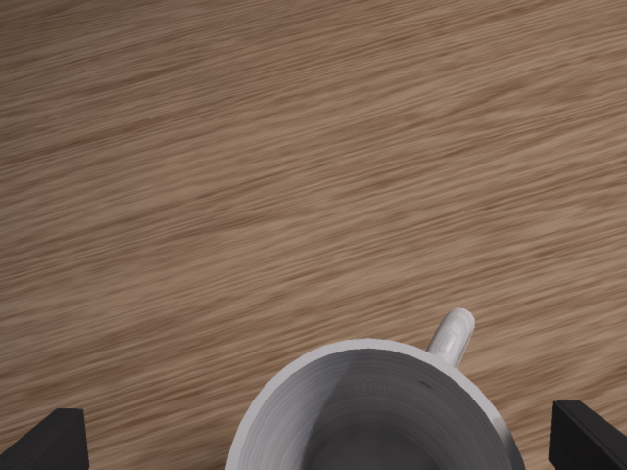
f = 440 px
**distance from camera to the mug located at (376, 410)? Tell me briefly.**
18.2 cm from the camera.

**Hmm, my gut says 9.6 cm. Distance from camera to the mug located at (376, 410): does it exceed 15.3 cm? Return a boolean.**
True

